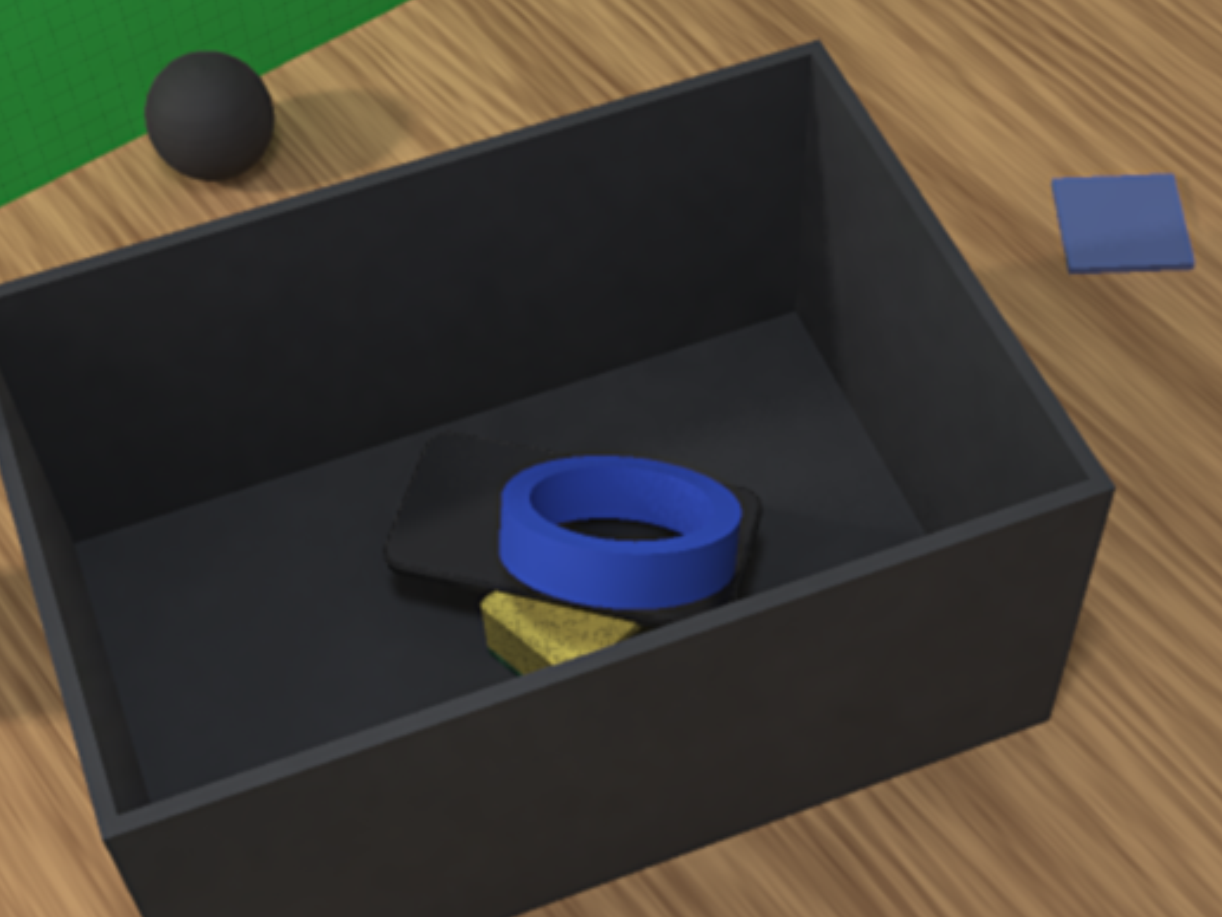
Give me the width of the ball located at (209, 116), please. ~6.4 centimeters
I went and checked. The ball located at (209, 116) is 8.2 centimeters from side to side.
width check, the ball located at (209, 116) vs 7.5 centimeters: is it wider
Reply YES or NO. YES
